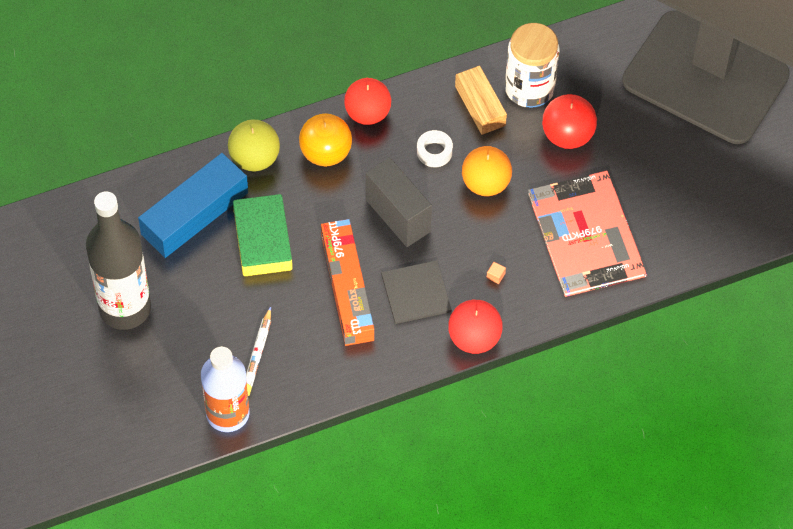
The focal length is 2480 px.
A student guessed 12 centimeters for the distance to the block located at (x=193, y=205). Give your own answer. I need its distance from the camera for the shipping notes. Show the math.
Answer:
Actual size: about 7.1 cm
Endpoints: (178, 185), (208, 224)
Size in pixels = sqrt((208 - 178)^2 + (224 - 185)^2) = 49 px
Depth = focal length * actual size / size in pixels = 2480 * 7.1 / 49 = 359.3 cm
